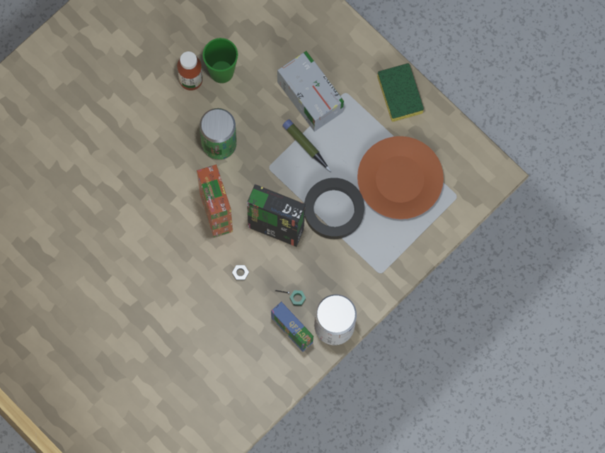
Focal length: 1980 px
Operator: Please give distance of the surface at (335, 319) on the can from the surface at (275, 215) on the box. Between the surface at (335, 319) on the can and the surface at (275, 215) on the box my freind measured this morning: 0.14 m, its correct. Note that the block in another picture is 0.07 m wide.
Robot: 0.14 m
